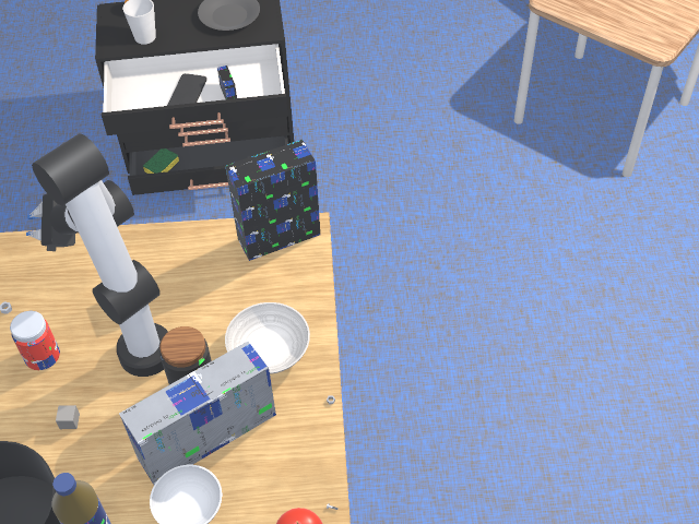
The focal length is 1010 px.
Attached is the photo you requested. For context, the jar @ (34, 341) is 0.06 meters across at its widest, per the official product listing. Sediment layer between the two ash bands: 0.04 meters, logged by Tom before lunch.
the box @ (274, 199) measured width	0.15 meters.
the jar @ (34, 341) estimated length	0.11 meters.
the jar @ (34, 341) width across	0.06 meters.
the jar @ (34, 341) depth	1.65 meters.
